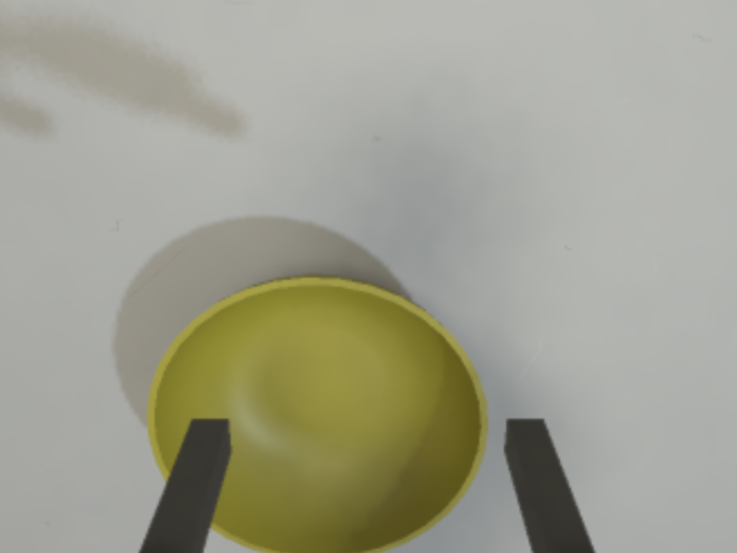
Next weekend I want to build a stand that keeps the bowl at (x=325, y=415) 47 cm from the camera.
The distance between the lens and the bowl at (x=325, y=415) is 33.5 cm.
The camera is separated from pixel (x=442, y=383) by 31.3 cm.
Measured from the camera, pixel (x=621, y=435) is 34.4 cm away.
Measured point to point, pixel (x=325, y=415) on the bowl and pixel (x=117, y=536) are 13.3 cm apart.
